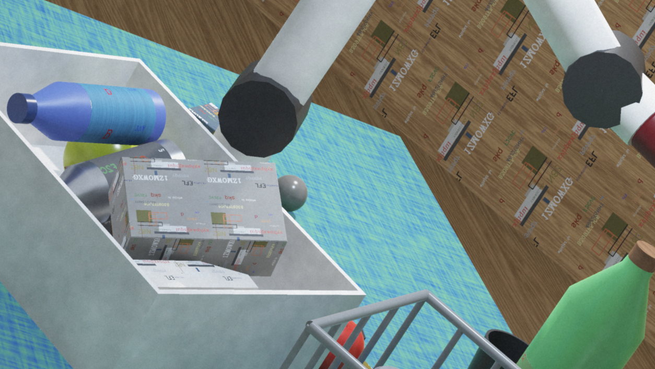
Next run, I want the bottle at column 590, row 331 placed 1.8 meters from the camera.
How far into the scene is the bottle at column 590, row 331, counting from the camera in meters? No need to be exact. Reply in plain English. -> Looks like 2.2 meters.
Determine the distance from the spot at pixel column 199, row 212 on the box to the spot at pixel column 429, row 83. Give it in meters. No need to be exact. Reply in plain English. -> Roughly 3.7 meters.
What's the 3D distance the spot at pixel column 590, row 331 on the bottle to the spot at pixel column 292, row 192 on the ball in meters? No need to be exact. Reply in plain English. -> About 0.5 meters, straight-line.
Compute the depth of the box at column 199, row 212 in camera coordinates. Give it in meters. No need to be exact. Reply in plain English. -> Looks like 2.2 meters.
